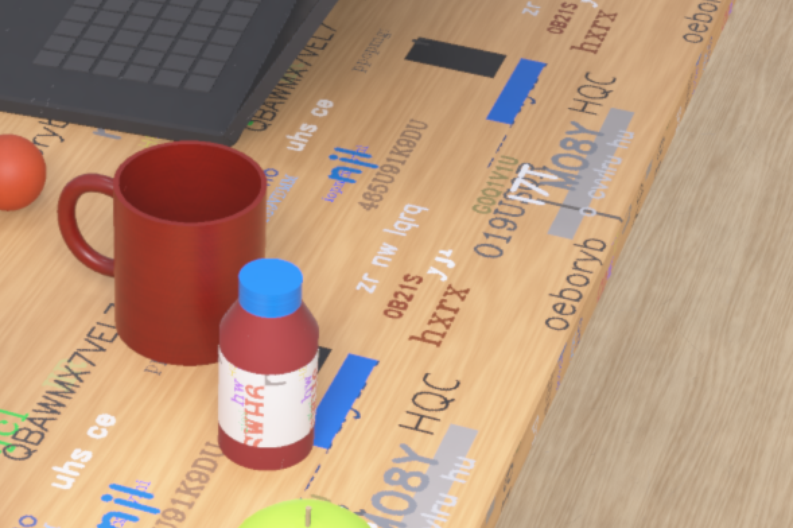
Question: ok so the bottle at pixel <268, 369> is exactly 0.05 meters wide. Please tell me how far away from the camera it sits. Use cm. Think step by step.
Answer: Physical size = 5.0 cm (given)
Edges: (220, 363), (317, 366)
Size in pixels = sqrt((317 - 220)^2 + (366 - 363)^2) = 97 px
Focal length: about 2440 px
Distance = focal length * physical size / size in pixels = 2440 * 5.0 / 97 = 125.8 cm
